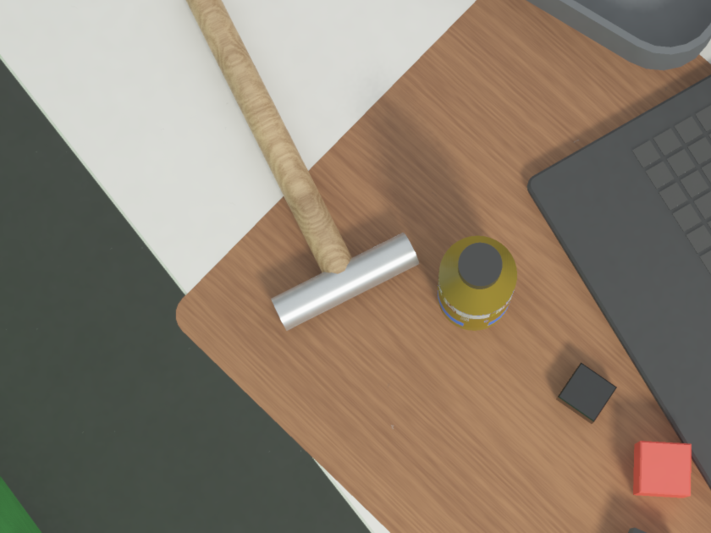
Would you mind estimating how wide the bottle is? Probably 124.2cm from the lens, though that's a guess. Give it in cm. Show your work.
Depth ≈ 114.4 cm
Endpoints: (439, 273), (512, 292)
Span in pixels = √((512 − 439)² + (292 − 273)²) = 75 px
Focal length ≈ 1650 px
Actual span = depth × span in pixels / focal length = 114.4 × 75 / 1650 = 5.2 cm
